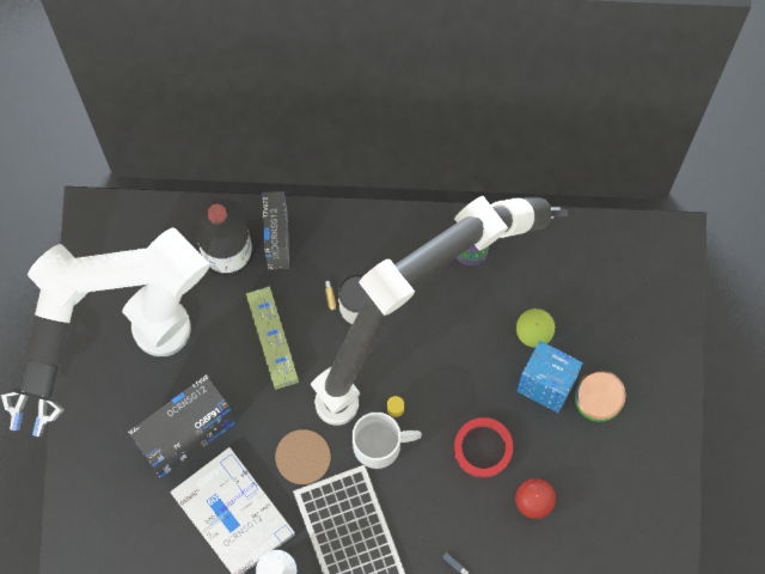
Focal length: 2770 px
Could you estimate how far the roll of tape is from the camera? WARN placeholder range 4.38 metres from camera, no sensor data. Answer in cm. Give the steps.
True size ≈ 9.8 cm
Opposite edges: (454, 447), (512, 447)
Apparent size = 512 - 454 = 58 px
Distance = focal length · true size / apparent size = 2770 · 9.8 / 58 = 468.0 cm
